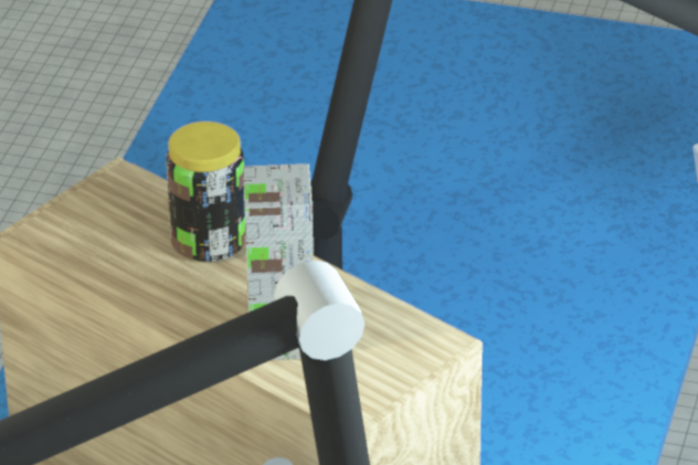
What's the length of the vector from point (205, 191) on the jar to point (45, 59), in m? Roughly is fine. 2.4 m.
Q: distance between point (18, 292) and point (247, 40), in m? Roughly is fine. 1 m.
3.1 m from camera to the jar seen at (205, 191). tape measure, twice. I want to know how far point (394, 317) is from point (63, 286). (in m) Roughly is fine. 0.3 m.
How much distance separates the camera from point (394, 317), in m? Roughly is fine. 3.1 m.
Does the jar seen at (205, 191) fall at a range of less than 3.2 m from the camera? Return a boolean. True
